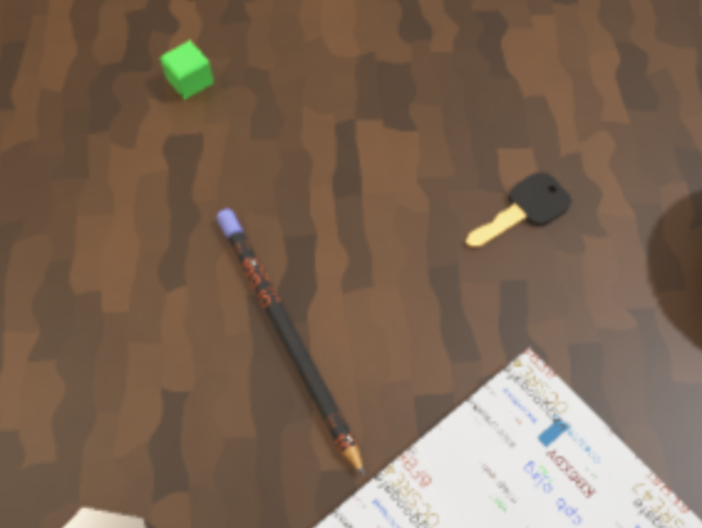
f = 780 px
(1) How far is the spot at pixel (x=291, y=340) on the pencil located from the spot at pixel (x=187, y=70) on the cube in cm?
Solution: About 14.6 cm
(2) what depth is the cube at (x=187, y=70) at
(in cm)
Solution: About 37.3 cm
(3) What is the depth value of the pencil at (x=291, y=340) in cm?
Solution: About 31.8 cm
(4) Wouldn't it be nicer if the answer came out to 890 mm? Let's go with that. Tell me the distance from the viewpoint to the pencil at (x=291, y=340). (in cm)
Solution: About 31.8 cm
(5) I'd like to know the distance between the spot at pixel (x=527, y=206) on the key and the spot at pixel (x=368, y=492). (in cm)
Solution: About 14.8 cm
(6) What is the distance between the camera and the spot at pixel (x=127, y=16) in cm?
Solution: About 41.3 cm
